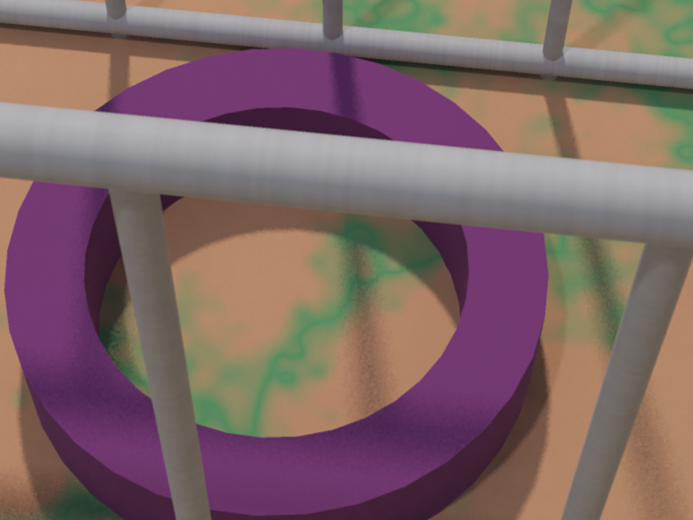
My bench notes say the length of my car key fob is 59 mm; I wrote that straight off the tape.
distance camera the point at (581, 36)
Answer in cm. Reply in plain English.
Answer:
The camera is separated from the point at (581, 36) by 39.2 cm.
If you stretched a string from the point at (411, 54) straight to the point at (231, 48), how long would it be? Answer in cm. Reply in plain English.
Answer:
Straight-line distance, the point at (411, 54) to the point at (231, 48): 4.2 cm.
